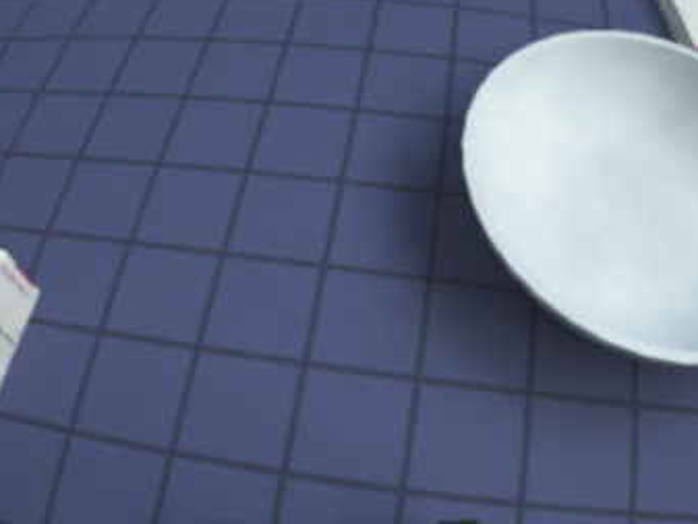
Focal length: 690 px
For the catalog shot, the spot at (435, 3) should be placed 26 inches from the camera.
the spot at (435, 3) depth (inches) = 10
